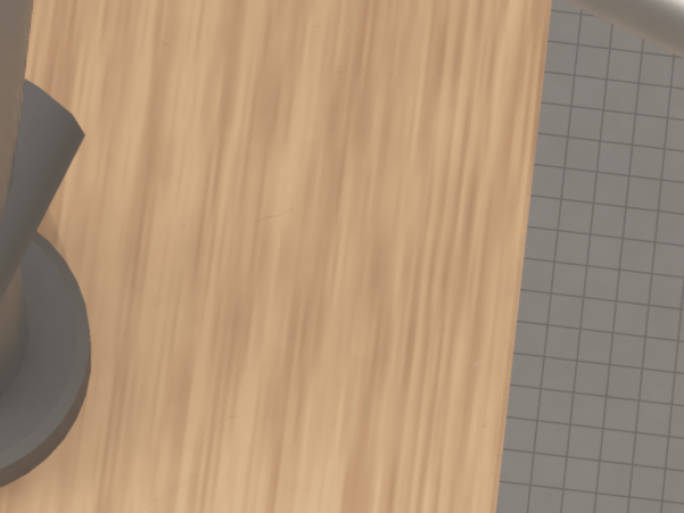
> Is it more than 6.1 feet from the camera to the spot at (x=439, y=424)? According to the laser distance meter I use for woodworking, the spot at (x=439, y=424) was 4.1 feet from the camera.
no
